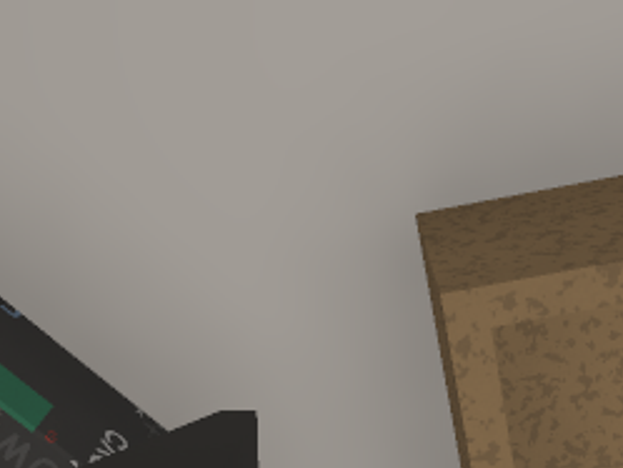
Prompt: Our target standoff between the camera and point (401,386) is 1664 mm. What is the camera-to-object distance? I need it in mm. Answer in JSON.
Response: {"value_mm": 224}

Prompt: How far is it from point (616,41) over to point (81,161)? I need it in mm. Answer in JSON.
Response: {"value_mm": 123}

